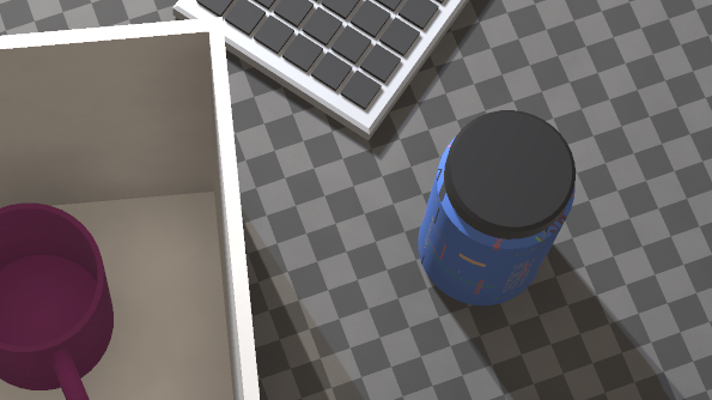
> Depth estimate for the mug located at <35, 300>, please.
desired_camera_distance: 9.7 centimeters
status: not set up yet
101.6 centimeters or so.
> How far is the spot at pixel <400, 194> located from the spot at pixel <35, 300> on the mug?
Looks like 20.3 centimeters.
